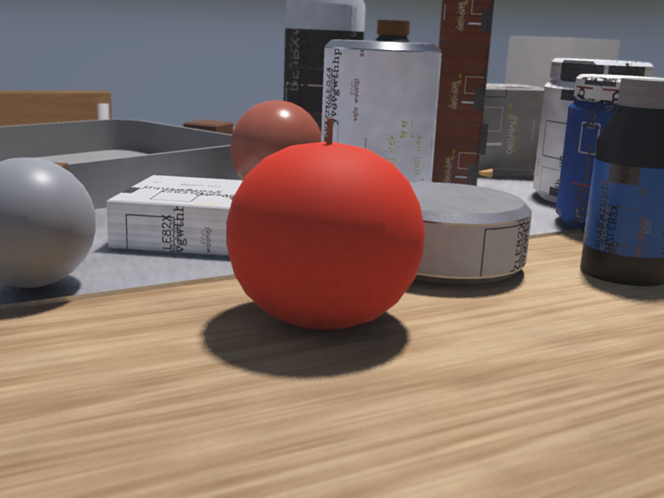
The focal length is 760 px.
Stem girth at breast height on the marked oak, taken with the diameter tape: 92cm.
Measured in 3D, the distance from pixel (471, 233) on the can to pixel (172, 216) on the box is 15cm.
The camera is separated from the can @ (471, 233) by 36cm.
